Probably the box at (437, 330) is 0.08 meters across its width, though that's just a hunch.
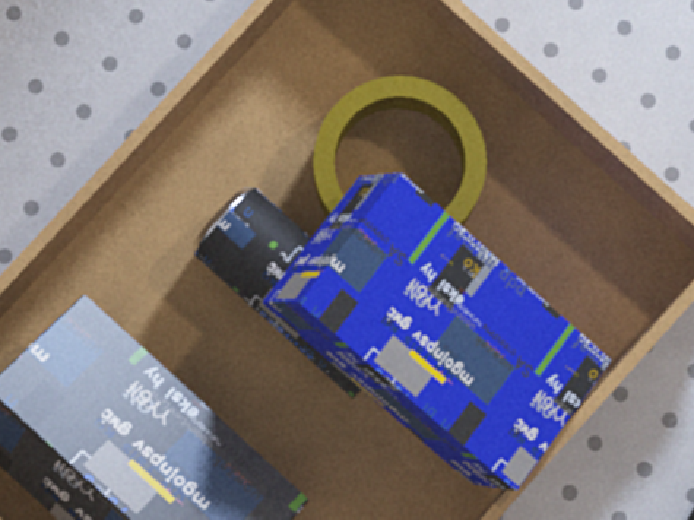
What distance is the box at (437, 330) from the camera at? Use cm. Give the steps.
True span ~ 10.7 cm
Endpoints: (377, 403), (500, 261)
Apparent span = sqrt((500 - 377)**2 + (403 - 261)**2) = 188 px
Focal length ~ 3140 px
Depth = focal length * true span / apparent span = 3140 * 10.7 / 188 = 178.7 cm
